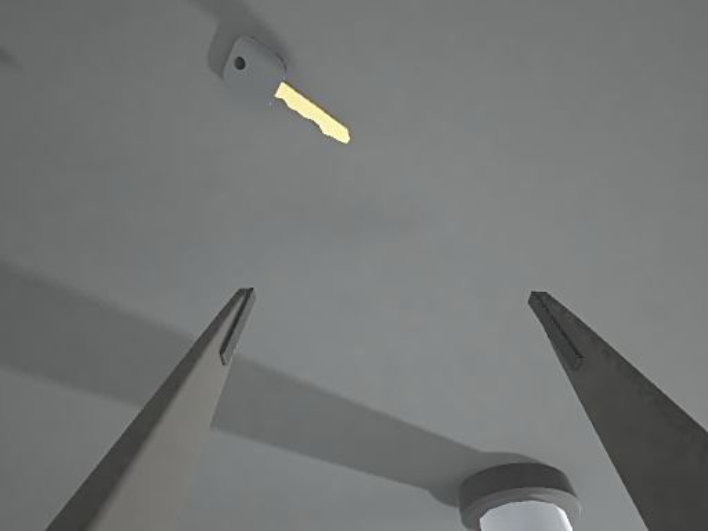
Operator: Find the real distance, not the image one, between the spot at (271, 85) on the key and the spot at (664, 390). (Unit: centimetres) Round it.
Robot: 27cm.
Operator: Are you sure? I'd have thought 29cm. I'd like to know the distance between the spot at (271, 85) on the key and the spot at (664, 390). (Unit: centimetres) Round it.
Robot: 27cm.
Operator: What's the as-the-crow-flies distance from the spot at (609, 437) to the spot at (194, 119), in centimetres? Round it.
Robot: 16cm.
